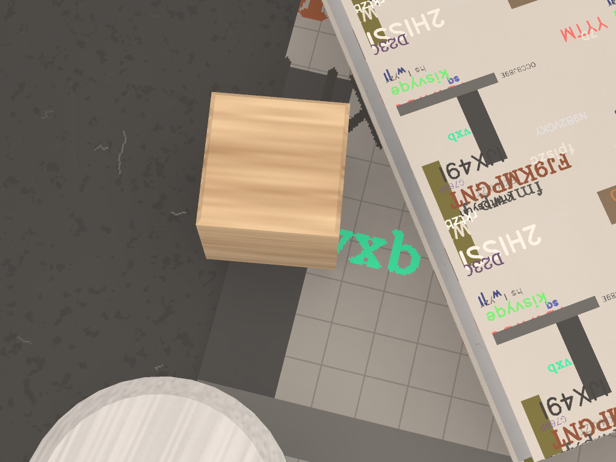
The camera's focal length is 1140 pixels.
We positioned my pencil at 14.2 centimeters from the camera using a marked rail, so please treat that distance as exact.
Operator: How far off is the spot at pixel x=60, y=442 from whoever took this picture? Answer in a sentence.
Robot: Relative to the camera, the spot at pixel x=60, y=442 sits at a depth of 21.3 centimeters.
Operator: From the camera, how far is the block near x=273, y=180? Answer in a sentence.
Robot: The distance from the camera to the block near x=273, y=180 is 32.6 centimeters.
